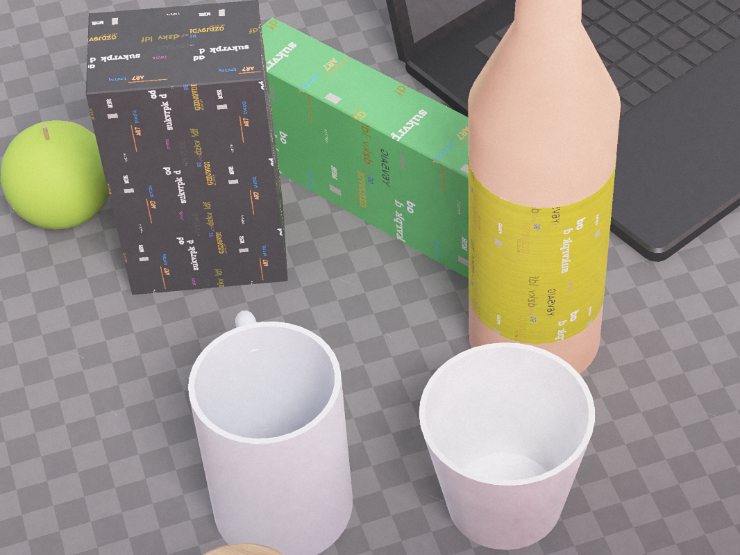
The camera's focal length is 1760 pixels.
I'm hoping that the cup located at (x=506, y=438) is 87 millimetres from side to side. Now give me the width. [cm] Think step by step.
Depth ~ 88.0 cm
Opposite edges: (434, 468), (594, 415)
Apparent size = sqrt((594 - 434)**2 + (468 - 415)**2) = 169 px
Actual size = depth * apparent size / focal length = 88.0 * 169 / 1760 = 8.4 cm
